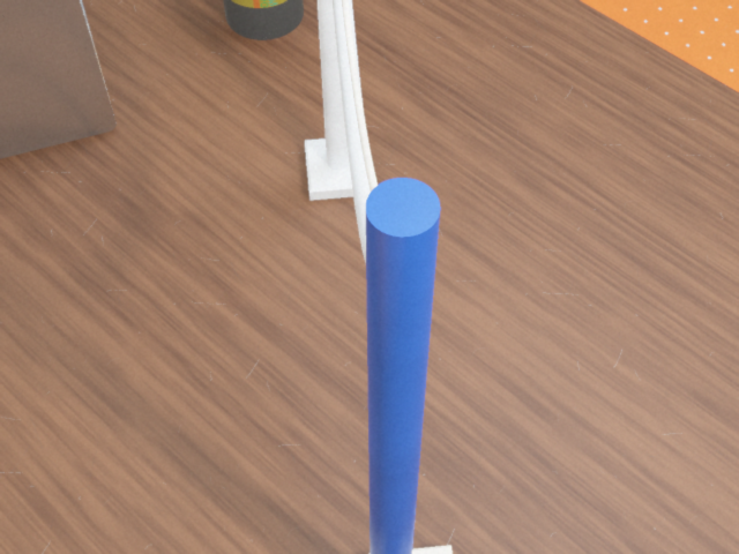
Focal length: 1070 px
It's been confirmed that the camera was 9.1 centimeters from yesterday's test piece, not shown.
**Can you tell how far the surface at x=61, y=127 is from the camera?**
92.2 centimeters.

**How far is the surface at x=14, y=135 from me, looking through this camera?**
91.1 centimeters.

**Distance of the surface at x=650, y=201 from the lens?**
90.4 centimeters.

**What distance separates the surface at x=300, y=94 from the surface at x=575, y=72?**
25.5 centimeters.

